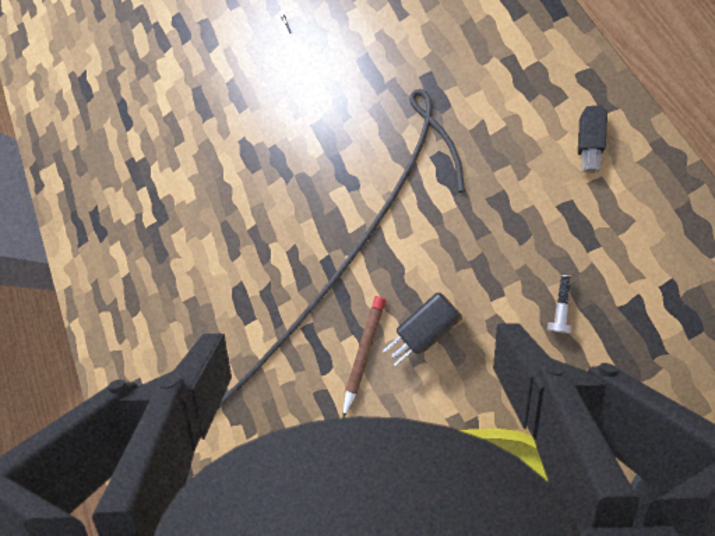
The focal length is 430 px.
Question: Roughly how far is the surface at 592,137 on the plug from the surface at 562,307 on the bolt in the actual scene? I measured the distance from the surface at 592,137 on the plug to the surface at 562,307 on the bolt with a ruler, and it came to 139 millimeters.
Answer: 139 millimeters.

